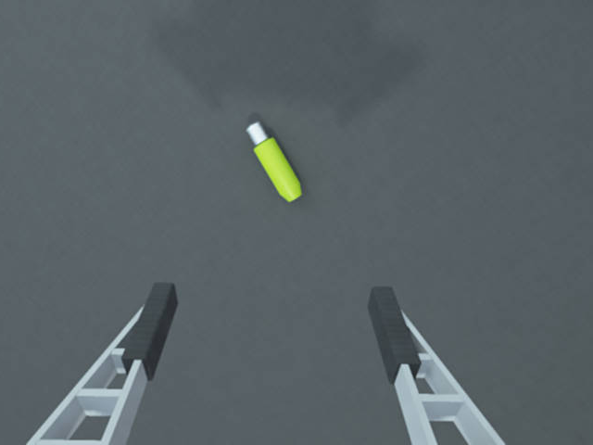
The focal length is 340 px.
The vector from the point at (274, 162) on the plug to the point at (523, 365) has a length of 21.5 cm.
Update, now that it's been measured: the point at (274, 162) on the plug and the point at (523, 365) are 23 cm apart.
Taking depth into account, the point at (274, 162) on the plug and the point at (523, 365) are 23 cm apart.
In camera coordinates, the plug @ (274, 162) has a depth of 22.6 cm.
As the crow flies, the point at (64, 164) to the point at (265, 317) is 19.9 cm.
